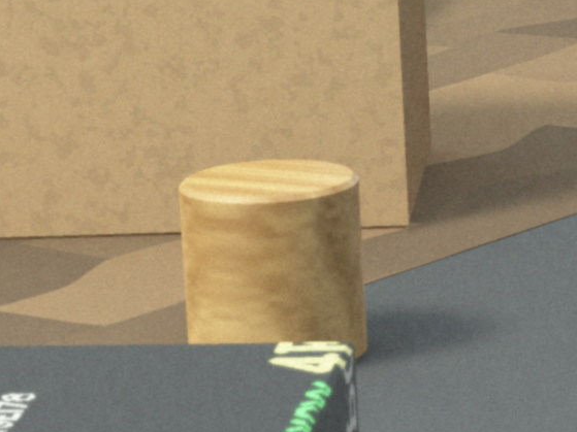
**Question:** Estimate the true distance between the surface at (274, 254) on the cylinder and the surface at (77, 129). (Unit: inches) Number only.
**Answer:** 5

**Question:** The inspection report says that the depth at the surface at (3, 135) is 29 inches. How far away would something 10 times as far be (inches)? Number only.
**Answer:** 290

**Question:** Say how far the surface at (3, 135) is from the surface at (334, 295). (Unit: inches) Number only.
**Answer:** 5

